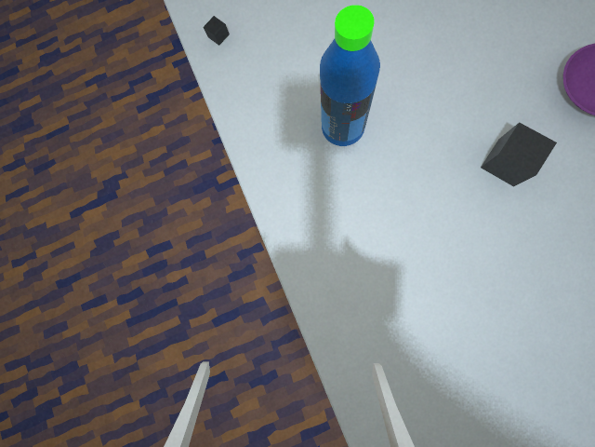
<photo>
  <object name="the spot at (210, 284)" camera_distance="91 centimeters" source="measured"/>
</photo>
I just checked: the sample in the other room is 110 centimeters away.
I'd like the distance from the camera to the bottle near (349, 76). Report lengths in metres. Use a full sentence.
In camera coordinates, the bottle near (349, 76) has a depth of 0.207 m.
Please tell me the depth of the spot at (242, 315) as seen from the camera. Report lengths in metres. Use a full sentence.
Seen from the camera, the spot at (242, 315) lies at a depth of 0.888 m.
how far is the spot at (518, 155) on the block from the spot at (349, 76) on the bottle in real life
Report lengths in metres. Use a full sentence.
As the crow flies, the spot at (349, 76) on the bottle to the spot at (518, 155) on the block is 0.152 m.
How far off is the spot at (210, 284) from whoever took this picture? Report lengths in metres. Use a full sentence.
Seen from the camera, the spot at (210, 284) lies at a depth of 0.91 m.
